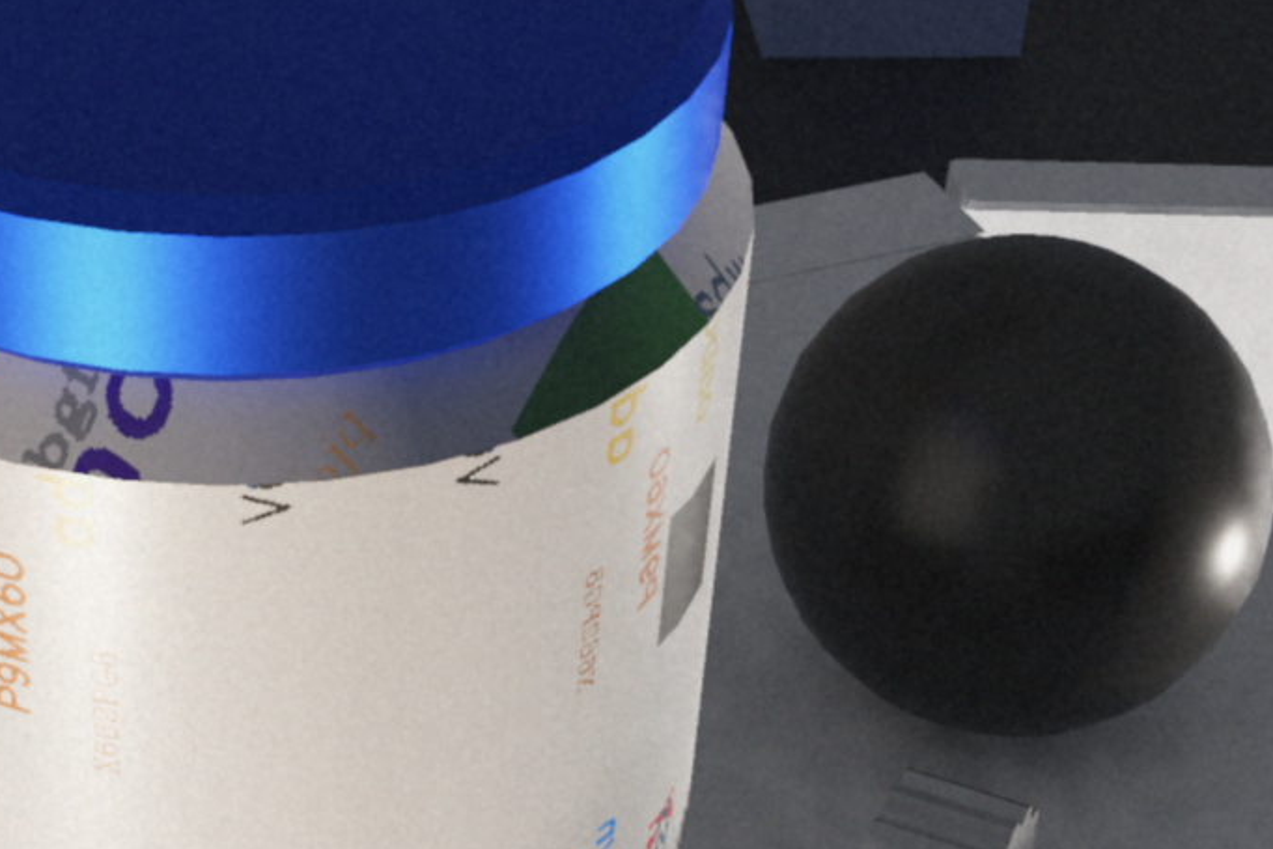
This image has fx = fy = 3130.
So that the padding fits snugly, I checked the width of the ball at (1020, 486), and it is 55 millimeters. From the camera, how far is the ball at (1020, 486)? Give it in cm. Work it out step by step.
Physical size ≈ 5.5 cm (your figure)
Edge pixels: (800, 354), (1234, 614)
Size in pixels = √((1234 − 800)² + (614 − 354)²) = 506 px
Distance from the camera = focal length × physical size / size in pixels = 3130 × 5.5 / 506 = 34.0 cm
